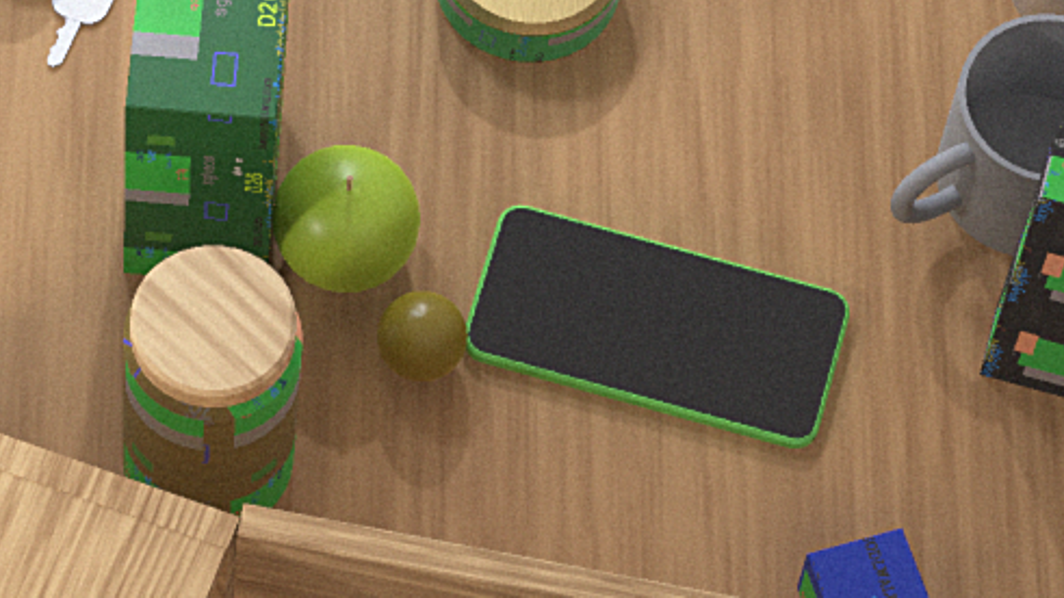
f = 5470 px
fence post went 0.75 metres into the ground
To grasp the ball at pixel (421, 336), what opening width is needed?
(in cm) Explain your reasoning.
Distance from the camera ≈ 238.3 cm
Edges: (378, 335), (466, 335)
Size in the image = 466 − 378 = 88 px
Real size = distance from the camera × size in the image / focal length = 238.3 × 88 / 5470 = 3.8 cm
